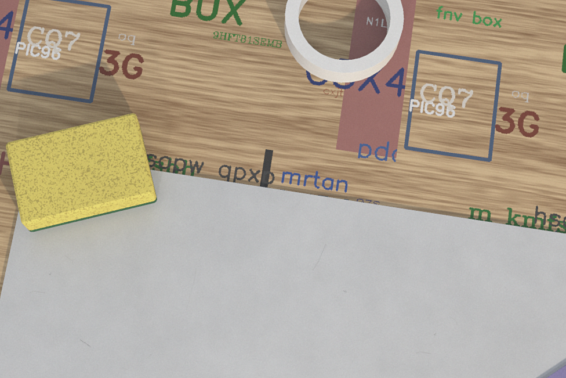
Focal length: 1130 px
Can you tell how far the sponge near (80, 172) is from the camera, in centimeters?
88.3 centimetres

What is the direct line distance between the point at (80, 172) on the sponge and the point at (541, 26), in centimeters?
40.4 centimetres

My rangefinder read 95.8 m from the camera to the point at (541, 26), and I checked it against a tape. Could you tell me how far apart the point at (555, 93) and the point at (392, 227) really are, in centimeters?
18 centimetres

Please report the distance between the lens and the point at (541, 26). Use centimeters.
Roughly 95.8 centimetres. The 95.8 m figure must have the wrong number or unit.

